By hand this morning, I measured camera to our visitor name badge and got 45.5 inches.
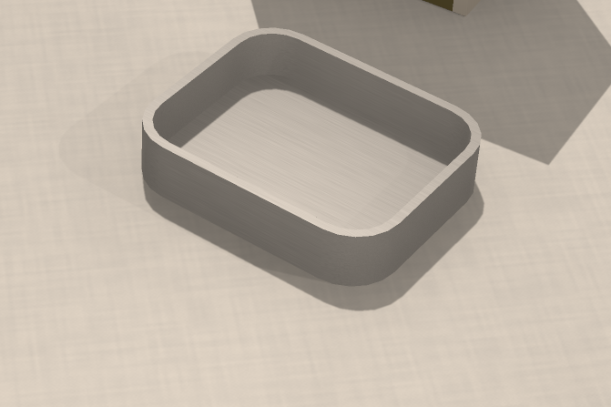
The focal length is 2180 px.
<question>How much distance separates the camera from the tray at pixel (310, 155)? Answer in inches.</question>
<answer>27.4 inches</answer>
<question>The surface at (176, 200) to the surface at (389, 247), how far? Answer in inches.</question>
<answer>2.8 inches</answer>
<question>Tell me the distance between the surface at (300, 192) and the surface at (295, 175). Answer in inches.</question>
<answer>0.3 inches</answer>
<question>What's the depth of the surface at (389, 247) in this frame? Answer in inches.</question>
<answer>25.6 inches</answer>
